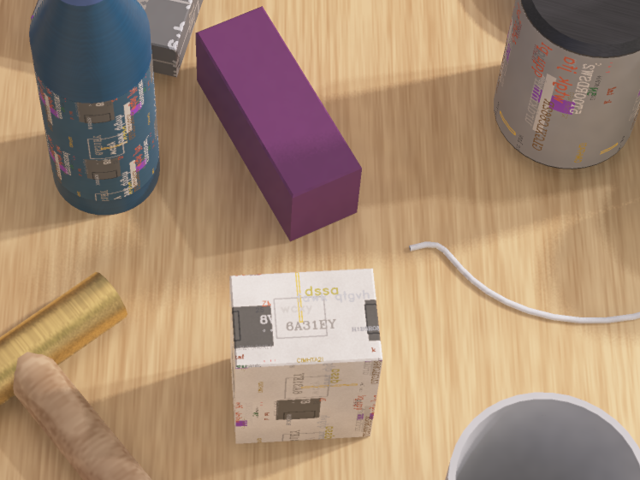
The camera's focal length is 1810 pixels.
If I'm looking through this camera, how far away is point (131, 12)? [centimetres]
81.3 cm

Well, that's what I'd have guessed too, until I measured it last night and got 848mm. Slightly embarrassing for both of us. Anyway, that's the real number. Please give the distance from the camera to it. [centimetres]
84.8 cm

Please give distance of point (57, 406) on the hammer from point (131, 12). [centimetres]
19.5 cm

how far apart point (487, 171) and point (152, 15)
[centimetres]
20.2 cm

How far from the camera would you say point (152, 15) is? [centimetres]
99.1 cm

